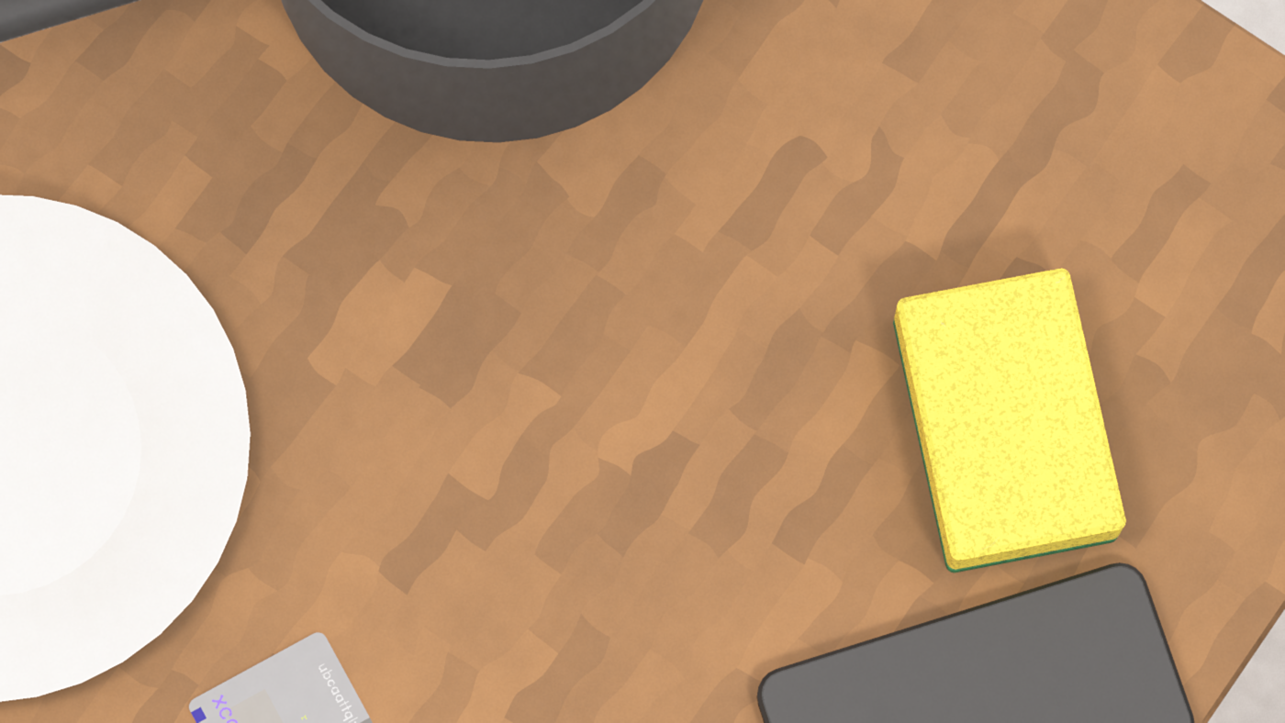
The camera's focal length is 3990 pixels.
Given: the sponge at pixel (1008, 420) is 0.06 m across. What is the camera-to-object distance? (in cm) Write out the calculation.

Real size = 6.0 cm (your figure)
Opposite edges: (918, 439), (1098, 400)
Size in the image = √((1098 − 918)² + (439 − 400)²) = 184 px
Depth = focal length × real size ÷ size in the image = 3990 × 6.0 ÷ 184 = 130.1 cm
